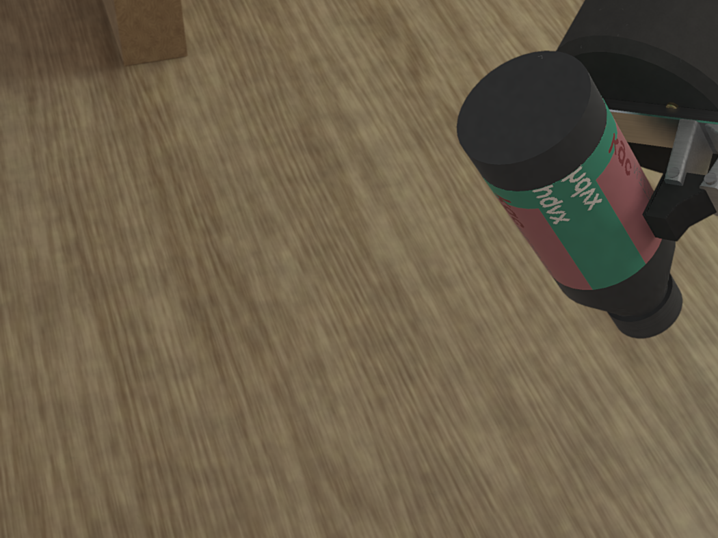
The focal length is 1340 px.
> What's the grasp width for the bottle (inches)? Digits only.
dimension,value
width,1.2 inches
1.2
